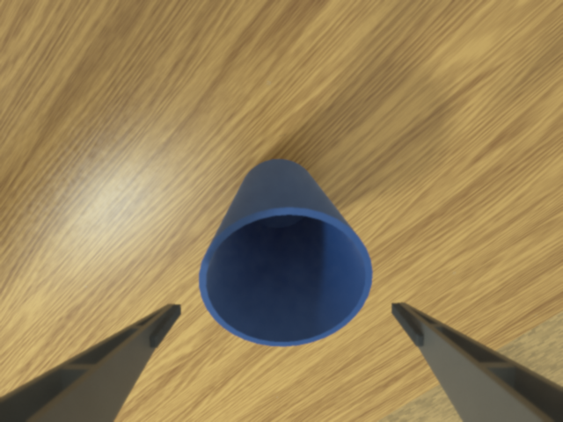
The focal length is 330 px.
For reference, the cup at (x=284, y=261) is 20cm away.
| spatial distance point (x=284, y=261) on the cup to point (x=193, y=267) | 8cm |
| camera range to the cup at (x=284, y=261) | 20cm |
